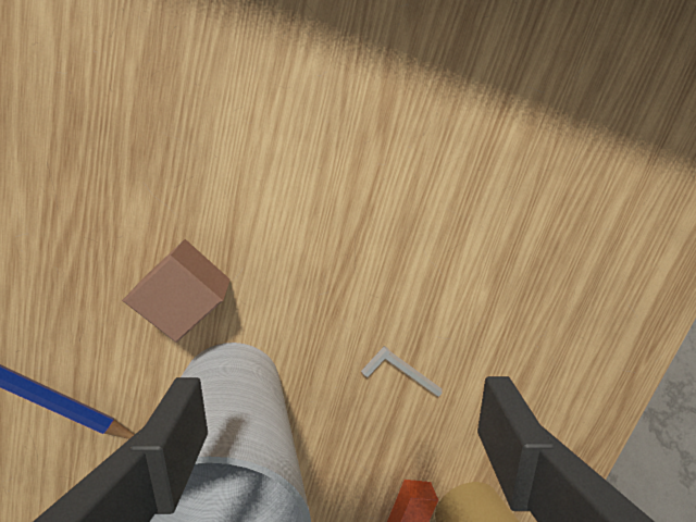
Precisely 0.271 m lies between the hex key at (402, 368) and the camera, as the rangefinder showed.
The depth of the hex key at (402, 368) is 0.271 m.
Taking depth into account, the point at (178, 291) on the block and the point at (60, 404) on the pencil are 0.116 m apart.
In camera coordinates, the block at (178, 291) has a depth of 0.199 m.
